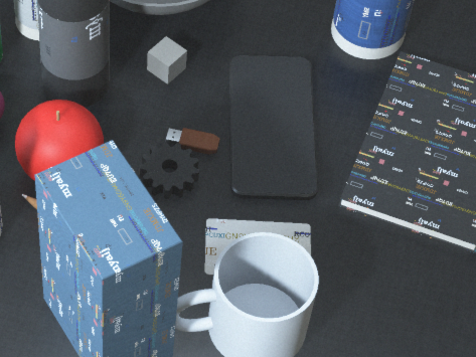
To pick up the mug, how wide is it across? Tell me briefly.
Something like 8.1 centimeters.
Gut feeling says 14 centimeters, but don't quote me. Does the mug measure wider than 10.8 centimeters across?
No
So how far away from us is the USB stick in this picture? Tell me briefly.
About 121 centimeters.
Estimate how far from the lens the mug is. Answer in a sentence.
It's roughly 113.2 centimeters from the lens.
